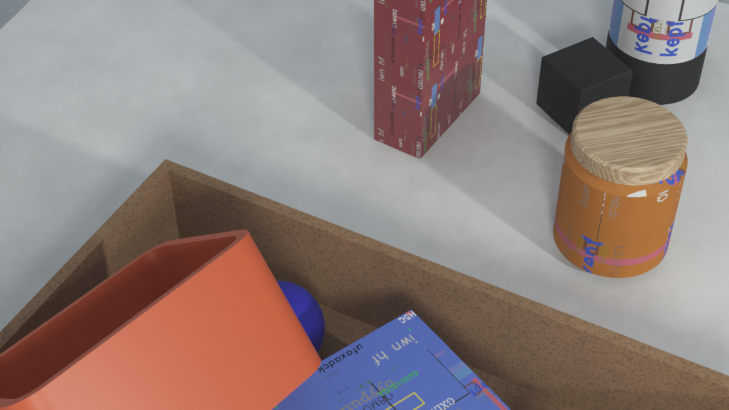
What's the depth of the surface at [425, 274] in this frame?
Approx. 75.1 centimetres.

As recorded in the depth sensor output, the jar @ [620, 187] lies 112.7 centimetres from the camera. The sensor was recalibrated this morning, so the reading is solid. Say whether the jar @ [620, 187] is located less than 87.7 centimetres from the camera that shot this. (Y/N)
N.

